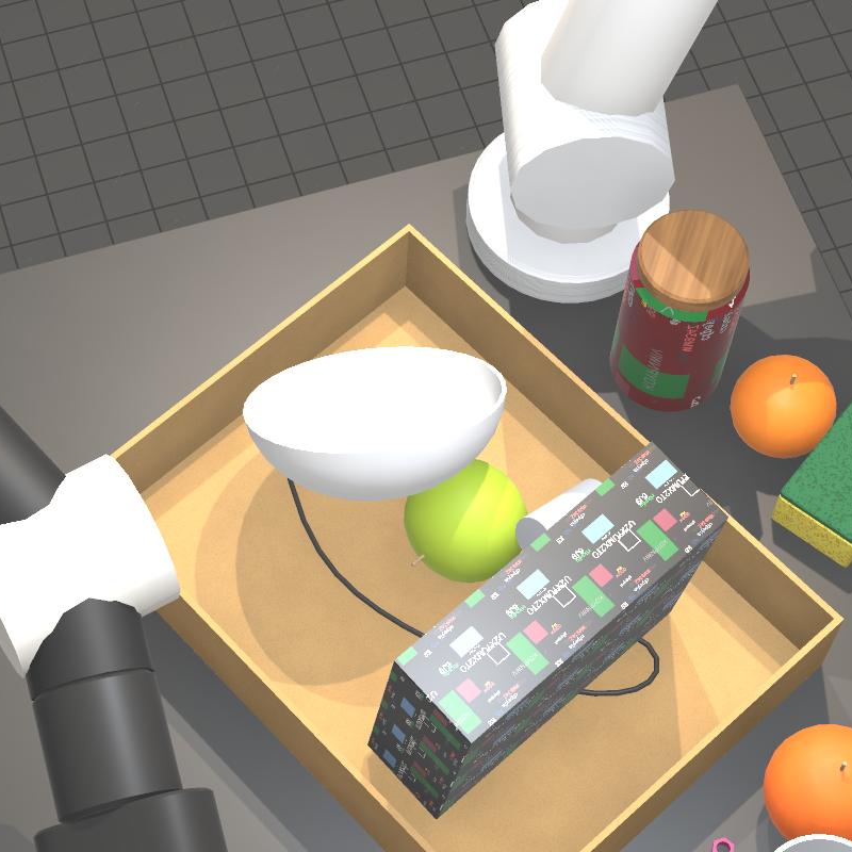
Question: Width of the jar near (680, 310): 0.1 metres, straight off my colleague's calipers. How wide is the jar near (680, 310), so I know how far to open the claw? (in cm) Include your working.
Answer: Physical size = 10.0 cm (given)
So the width is 10.0 cm.
